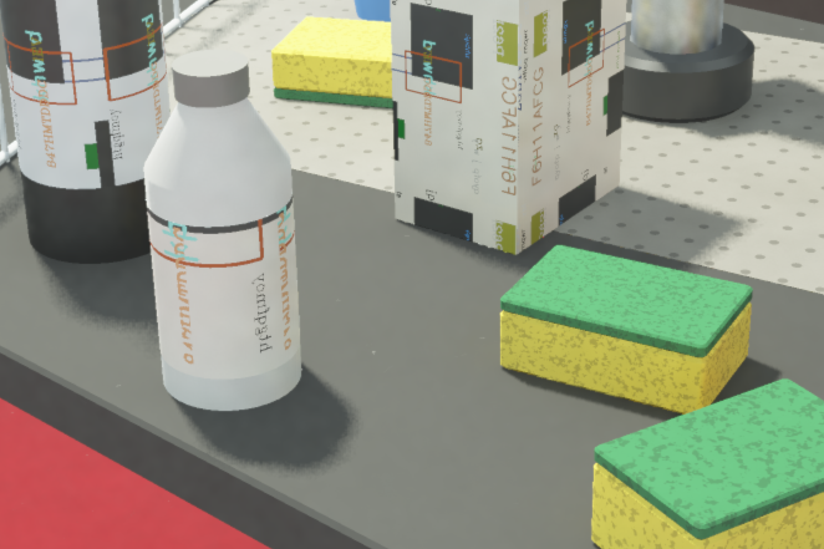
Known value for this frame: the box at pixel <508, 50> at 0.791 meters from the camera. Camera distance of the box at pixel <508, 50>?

0.791 meters

